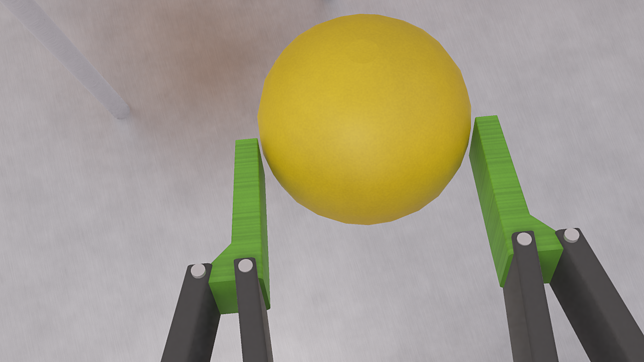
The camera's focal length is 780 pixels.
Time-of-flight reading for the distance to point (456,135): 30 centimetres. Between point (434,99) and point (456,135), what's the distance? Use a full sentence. The direct distance between point (434,99) and point (456,135) works out to 1.8 centimetres.
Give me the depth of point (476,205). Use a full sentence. The distance from the camera to point (476,205) is 133 centimetres.
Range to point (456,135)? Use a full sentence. Point (456,135) sits 30 centimetres from the camera.
